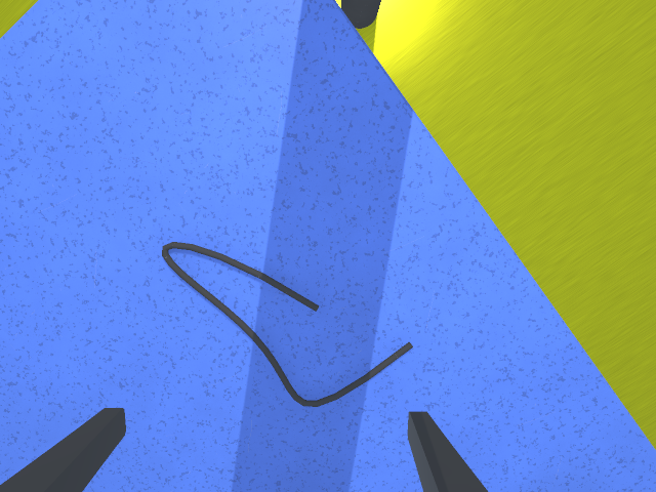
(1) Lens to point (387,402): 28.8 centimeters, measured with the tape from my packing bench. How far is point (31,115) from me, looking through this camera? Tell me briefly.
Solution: Depth: 25.2 centimeters.
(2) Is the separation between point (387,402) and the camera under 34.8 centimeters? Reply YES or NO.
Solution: YES
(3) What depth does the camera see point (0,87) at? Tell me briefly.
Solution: 24.9 centimeters from the camera.
